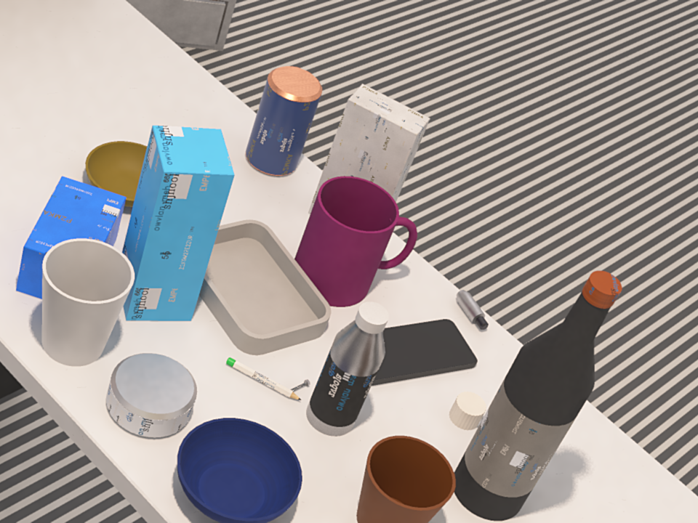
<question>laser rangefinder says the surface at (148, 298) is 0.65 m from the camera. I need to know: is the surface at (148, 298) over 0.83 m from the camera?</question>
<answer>No.</answer>
